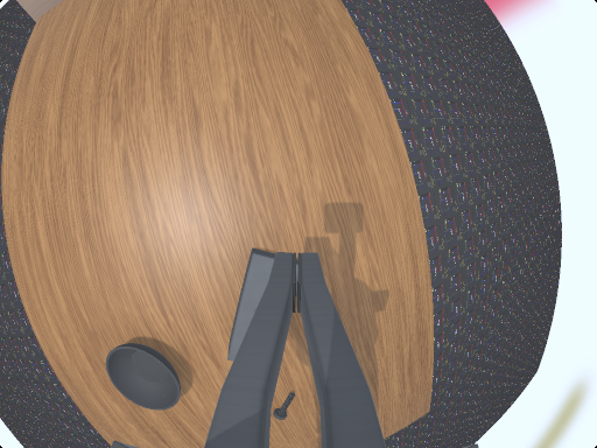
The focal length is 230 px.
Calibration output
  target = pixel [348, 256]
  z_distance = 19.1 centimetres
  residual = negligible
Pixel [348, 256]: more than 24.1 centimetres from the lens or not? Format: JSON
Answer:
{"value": false}
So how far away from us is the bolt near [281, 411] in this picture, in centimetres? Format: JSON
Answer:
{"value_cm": 17.2}
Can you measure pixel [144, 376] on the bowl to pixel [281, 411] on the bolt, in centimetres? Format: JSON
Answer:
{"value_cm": 13.6}
